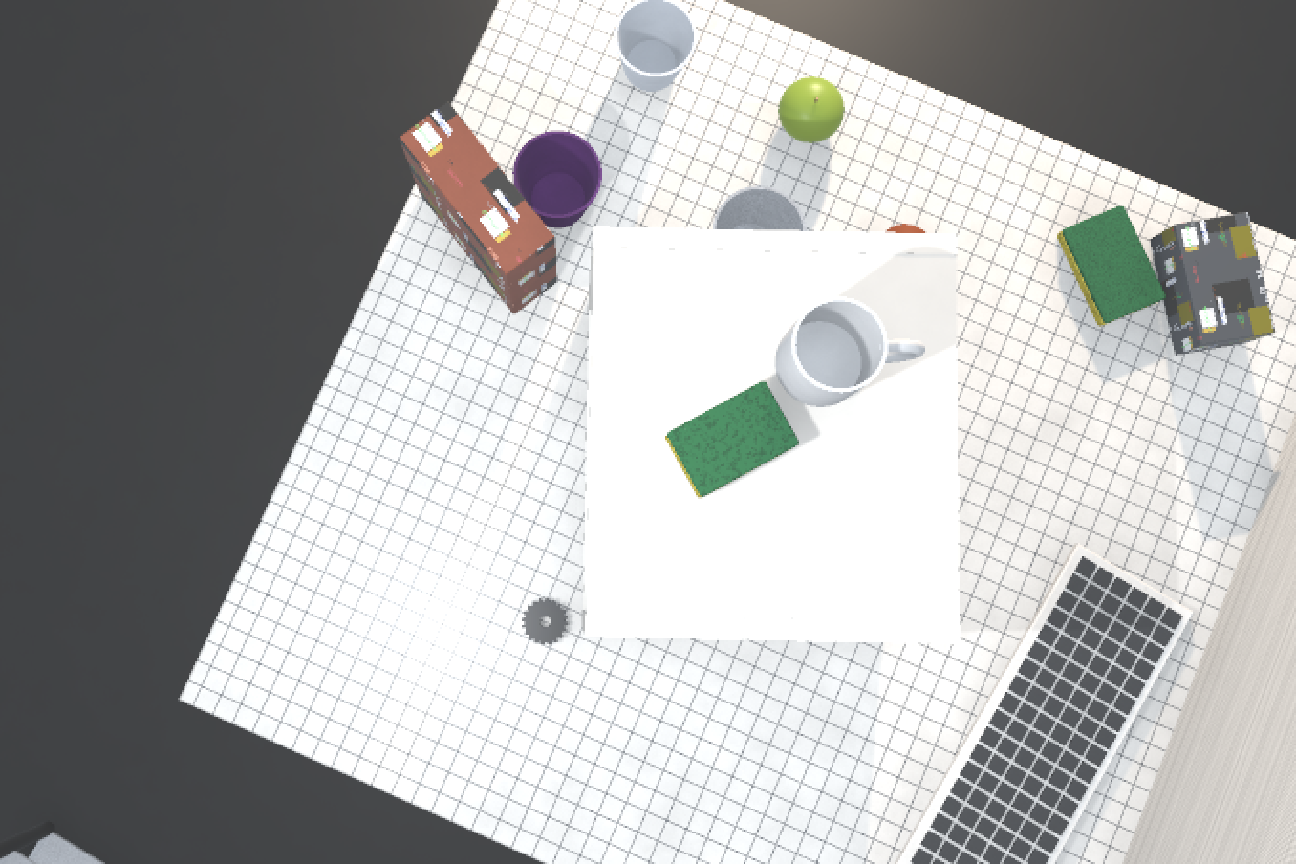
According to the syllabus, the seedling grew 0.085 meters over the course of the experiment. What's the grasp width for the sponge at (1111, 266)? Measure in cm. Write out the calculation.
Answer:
Depth ≈ 162.7 cm
Opposite edges: (1078, 280), (1144, 249)
Size in the image = √((1144 - 1078)² + (280 - 249)²) = 73 px
Focal length ≈ 1640 px
Actual size = depth · size in the image / focal length = 162.7 · 73 / 1640 = 7.2 cm
